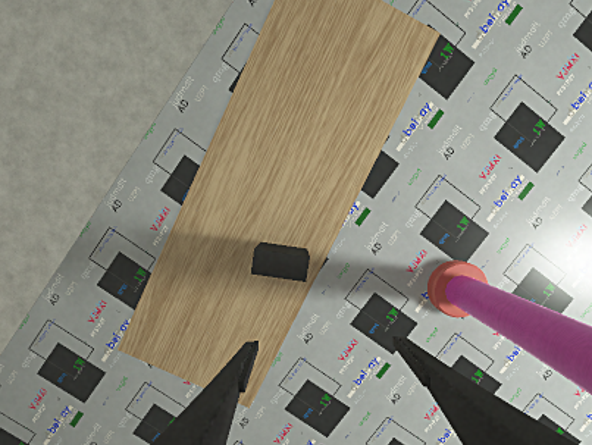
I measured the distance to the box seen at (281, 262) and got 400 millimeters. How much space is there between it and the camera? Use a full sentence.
Seen from the camera, the box seen at (281, 262) lies at a depth of 400 millimeters.

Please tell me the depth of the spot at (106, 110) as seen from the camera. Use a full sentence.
Relative to the camera, the spot at (106, 110) sits at a depth of 1267 millimeters.

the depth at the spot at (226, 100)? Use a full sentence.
Relative to the camera, the spot at (226, 100) sits at a depth of 475 millimeters.

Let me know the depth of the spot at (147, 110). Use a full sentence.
The spot at (147, 110) has a depth from the camera of 1268 millimeters.

